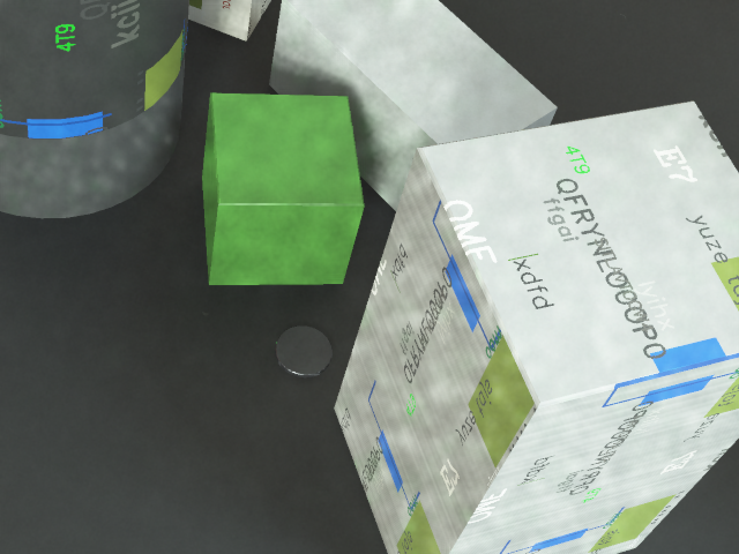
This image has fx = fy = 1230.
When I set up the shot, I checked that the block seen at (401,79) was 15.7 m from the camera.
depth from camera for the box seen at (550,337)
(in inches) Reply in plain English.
9.9 inches.
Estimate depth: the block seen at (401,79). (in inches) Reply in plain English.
About 15.7 inches, going by the photo. Is 15.7 m a typo?
